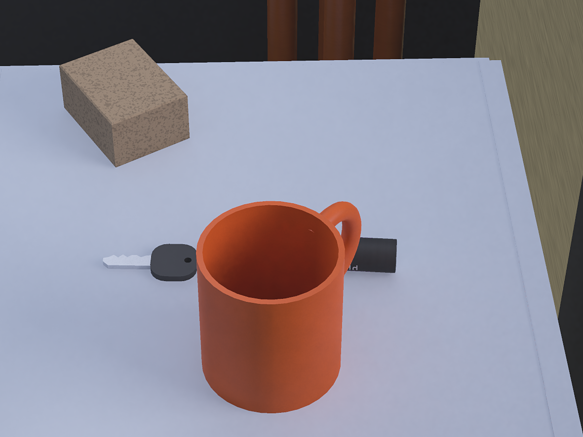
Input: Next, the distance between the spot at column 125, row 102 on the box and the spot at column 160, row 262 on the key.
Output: about 10.8 centimeters
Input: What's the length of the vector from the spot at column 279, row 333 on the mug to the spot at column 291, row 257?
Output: about 6.7 centimeters
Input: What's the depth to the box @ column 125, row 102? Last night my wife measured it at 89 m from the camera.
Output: I think there's been a mix-up: it looks like 89.3 centimeters, not 89 m.
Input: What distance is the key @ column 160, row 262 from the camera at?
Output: about 83.9 centimeters
